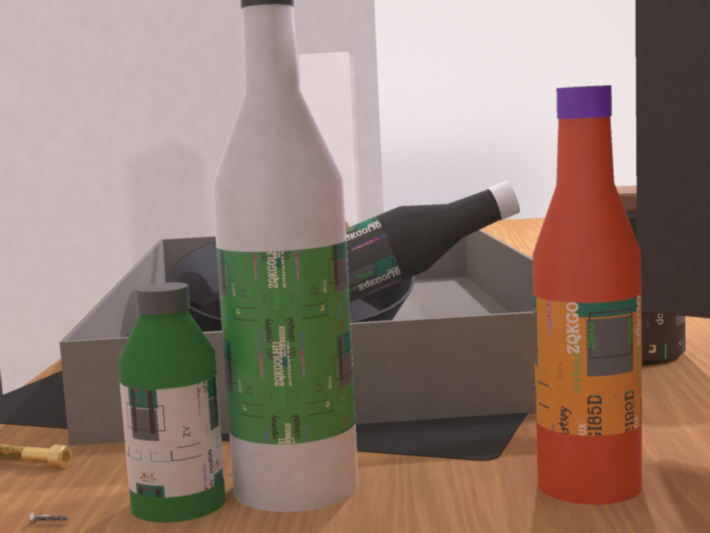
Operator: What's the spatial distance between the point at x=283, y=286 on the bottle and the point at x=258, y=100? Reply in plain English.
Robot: I'd say 10.4 cm.
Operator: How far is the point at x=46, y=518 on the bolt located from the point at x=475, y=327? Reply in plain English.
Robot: Close to 31.8 cm.
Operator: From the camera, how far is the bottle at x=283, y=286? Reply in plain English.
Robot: Its depth is about 55.5 cm.
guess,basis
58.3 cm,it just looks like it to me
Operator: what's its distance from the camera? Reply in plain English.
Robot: 55.5 cm, roughly.
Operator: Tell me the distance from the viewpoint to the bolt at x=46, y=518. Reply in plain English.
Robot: Close to 57.4 cm.
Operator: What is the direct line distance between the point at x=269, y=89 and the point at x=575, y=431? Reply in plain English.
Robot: Approximately 25.5 cm.
